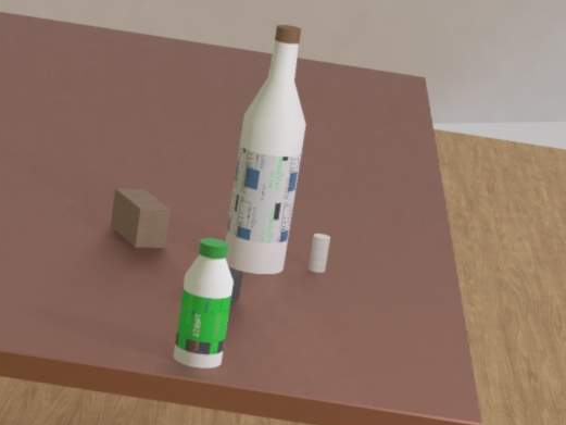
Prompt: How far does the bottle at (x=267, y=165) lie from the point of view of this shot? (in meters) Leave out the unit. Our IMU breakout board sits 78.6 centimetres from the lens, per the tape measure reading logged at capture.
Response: 2.44

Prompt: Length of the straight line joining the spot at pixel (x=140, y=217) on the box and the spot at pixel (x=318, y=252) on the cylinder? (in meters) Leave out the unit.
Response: 0.23

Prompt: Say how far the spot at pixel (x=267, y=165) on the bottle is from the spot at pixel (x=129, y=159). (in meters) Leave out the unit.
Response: 0.53

